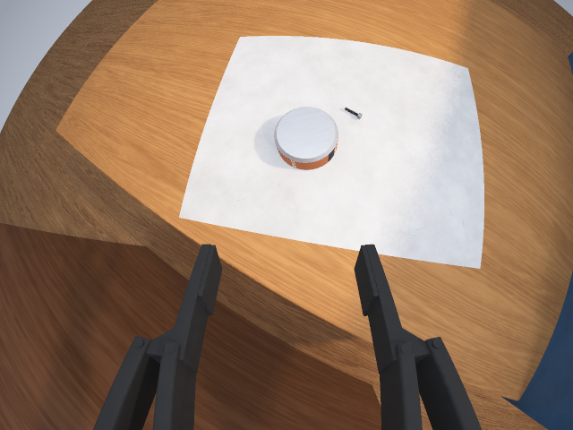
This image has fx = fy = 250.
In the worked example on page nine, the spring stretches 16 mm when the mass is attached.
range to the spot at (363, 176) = 332 mm
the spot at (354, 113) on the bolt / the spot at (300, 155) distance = 115 mm
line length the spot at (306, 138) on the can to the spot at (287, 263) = 163 mm
